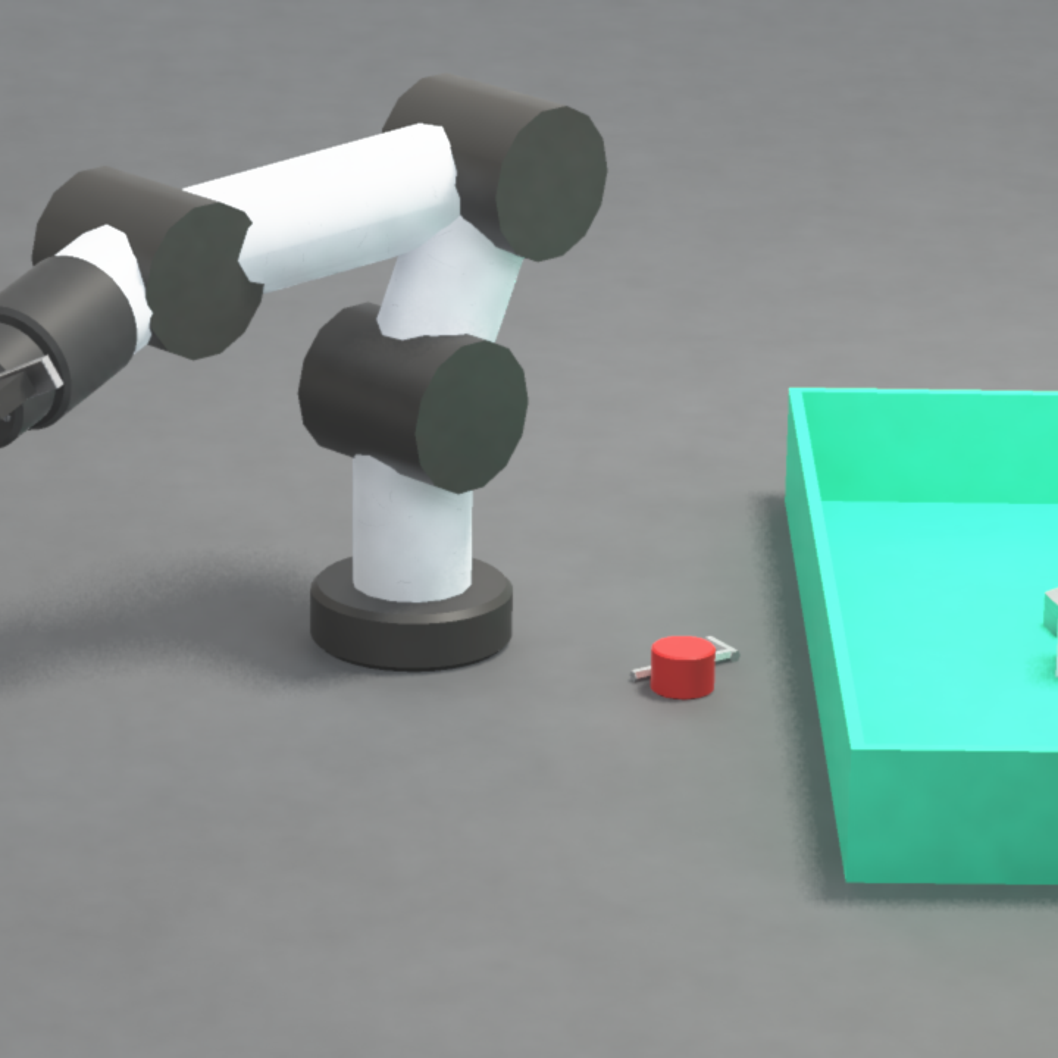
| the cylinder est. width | 4 centimeters. |
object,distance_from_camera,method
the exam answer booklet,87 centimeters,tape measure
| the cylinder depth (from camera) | 290 centimeters. |
